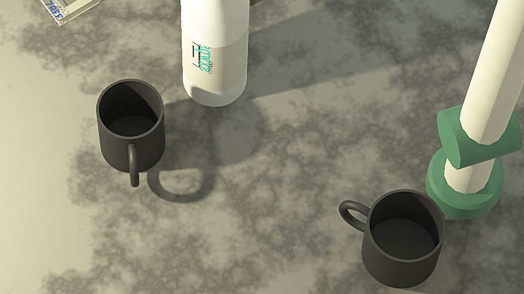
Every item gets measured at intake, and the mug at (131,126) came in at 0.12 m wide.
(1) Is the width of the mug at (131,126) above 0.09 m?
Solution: Yes.
